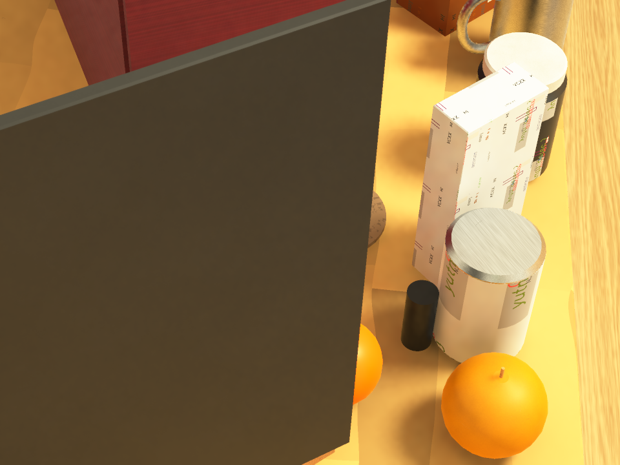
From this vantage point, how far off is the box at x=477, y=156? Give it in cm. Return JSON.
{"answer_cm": 94.3}
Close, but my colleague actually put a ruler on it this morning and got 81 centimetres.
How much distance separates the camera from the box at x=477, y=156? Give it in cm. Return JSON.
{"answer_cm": 81}
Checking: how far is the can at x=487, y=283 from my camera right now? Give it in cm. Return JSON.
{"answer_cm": 78.9}
